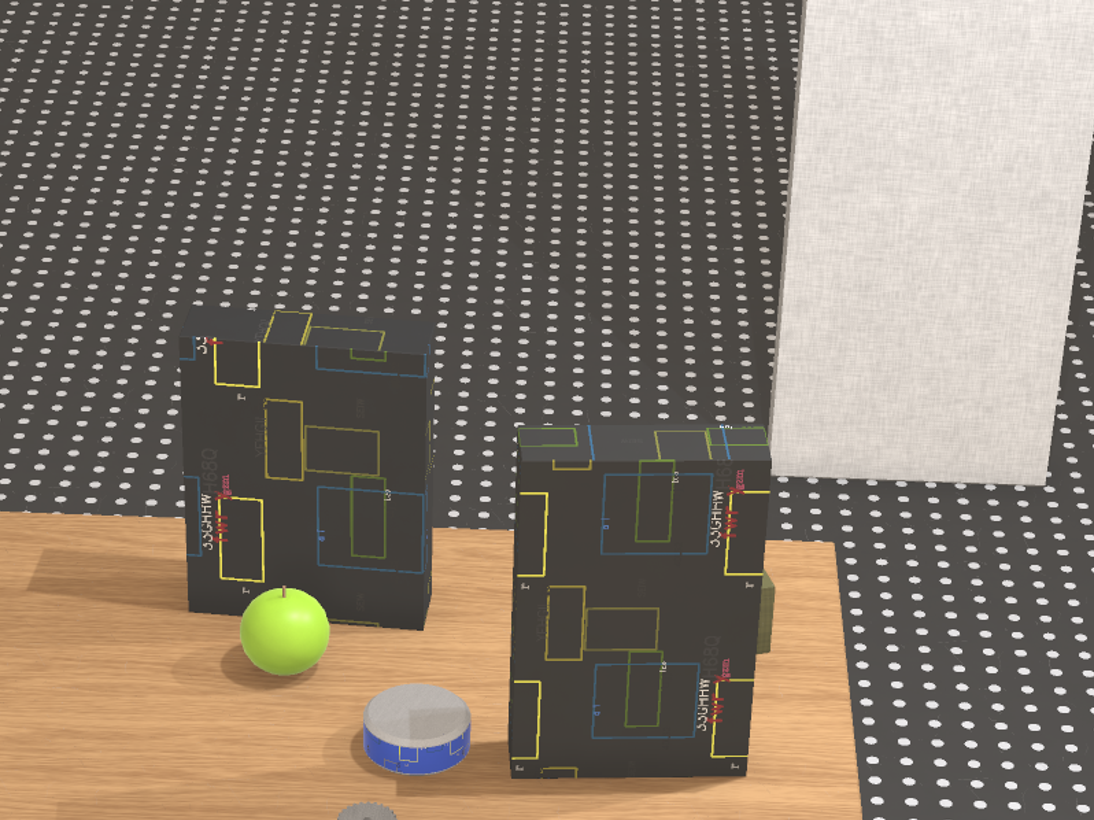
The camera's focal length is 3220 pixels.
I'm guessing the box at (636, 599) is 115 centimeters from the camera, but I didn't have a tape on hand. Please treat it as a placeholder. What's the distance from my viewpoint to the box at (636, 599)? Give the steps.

Real size: about 18.8 cm
Edge pixels: (513, 597), (760, 605)
Apparent size = sqrt((760 - 513)^2 + (605 - 597)^2) = 247 px
Depth = focal length * real size / apparent size = 3220 * 18.8 / 247 = 245.1 cm
